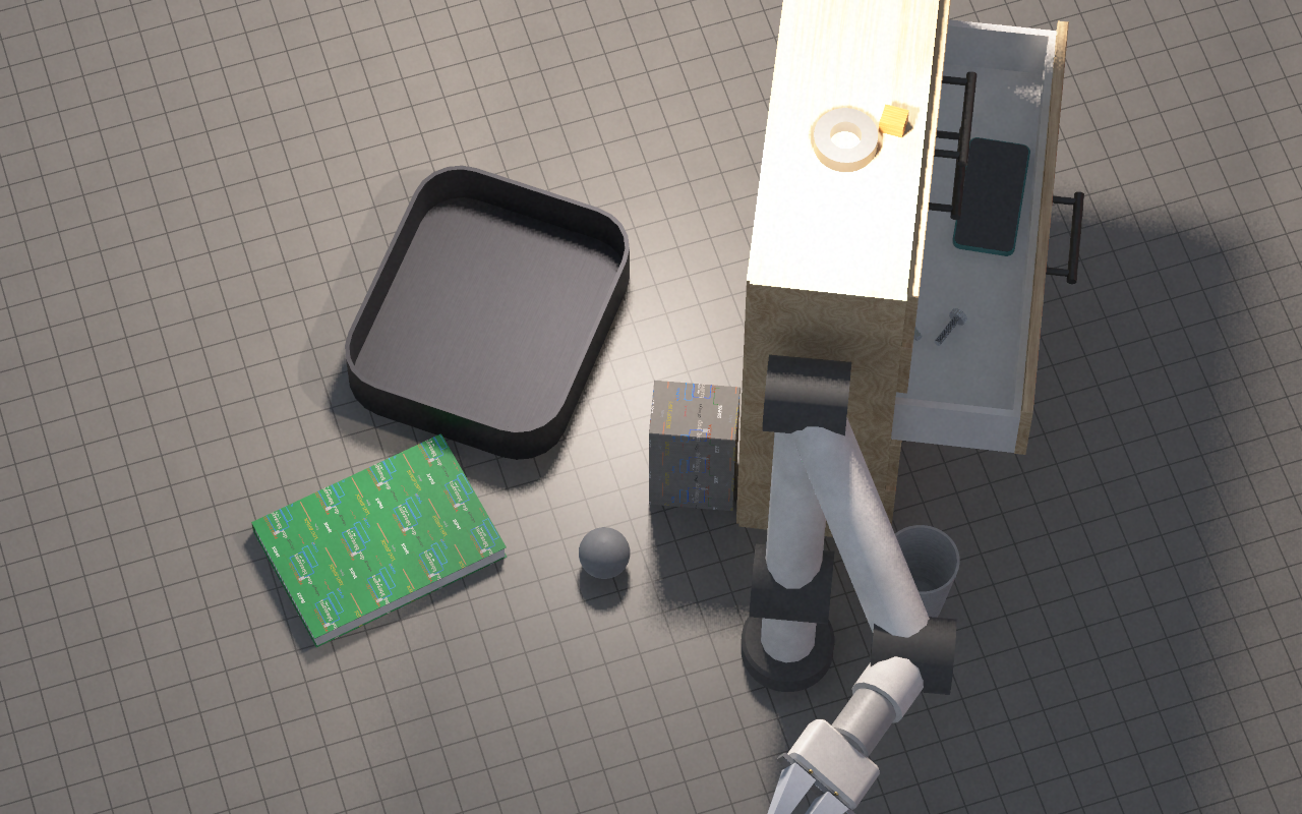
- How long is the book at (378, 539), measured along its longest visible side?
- Roughly 24 cm
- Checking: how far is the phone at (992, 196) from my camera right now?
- Roughly 449 cm
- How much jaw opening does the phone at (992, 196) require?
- Roughly 6 cm
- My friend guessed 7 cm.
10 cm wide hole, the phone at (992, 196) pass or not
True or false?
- True
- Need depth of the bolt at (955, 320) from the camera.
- Roughly 441 cm
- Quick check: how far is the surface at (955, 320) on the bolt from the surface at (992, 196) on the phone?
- Roughly 16 cm
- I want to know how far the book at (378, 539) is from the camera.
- Roughly 453 cm
